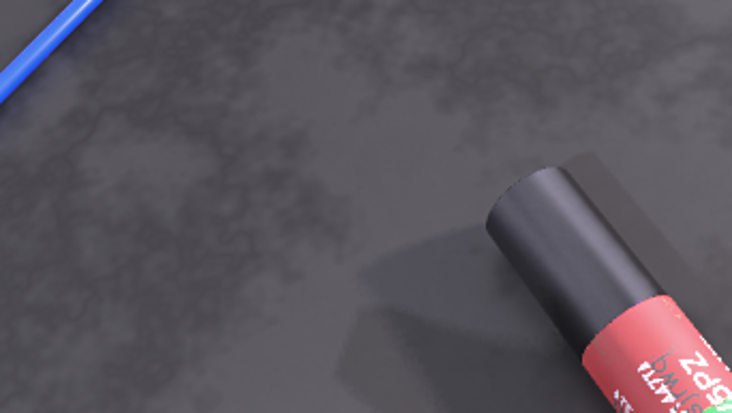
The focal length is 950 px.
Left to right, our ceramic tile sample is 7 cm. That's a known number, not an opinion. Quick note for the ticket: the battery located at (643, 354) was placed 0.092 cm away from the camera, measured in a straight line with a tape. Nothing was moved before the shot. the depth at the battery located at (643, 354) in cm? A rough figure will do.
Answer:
I think there's been a mix-up: it looks like 14 cm, not 0.092 cm.
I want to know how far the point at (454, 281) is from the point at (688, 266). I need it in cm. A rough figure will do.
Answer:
4 cm.
